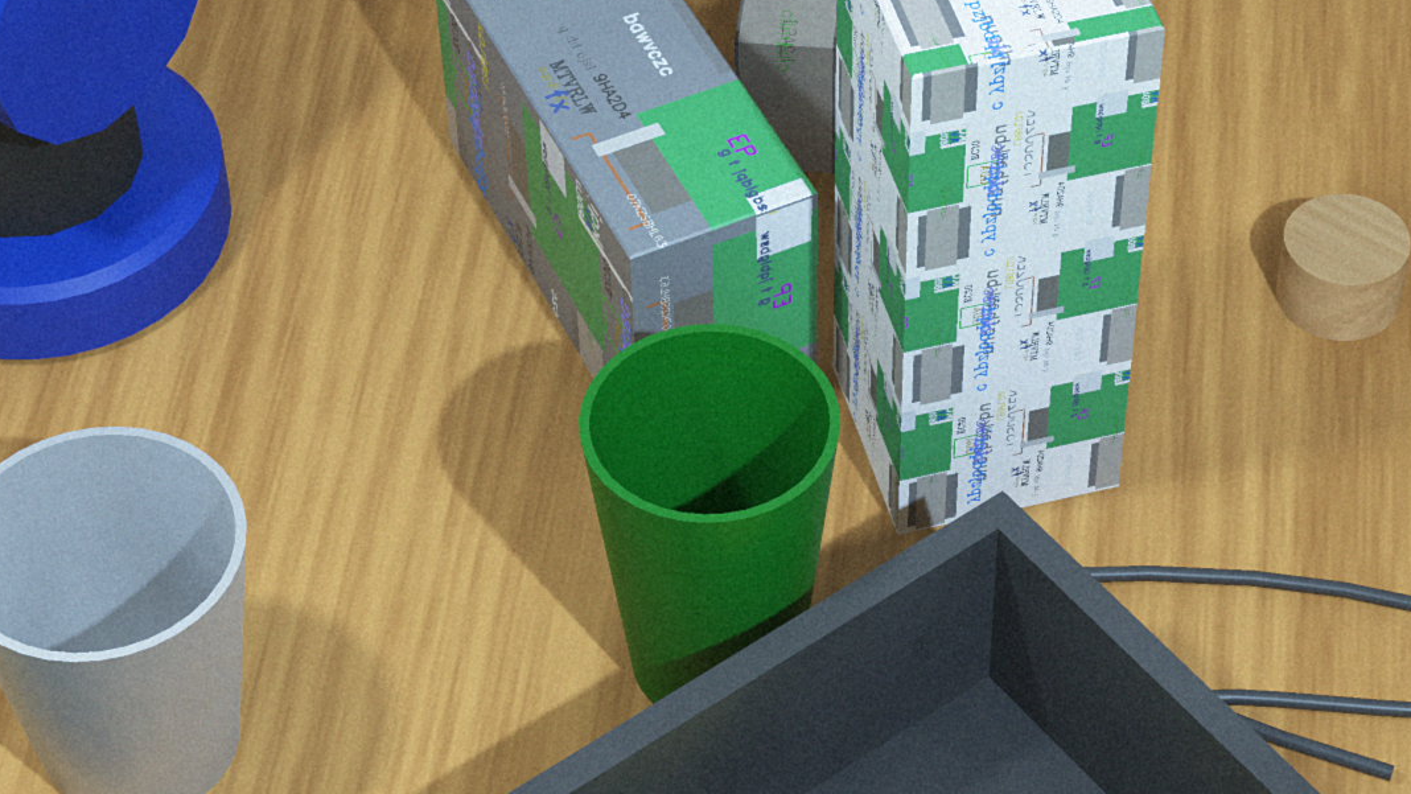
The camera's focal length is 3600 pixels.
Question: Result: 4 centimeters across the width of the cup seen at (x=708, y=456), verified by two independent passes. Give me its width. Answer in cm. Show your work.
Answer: Real size = 4.0 cm (your figure)
So the width is 4.0 cm.
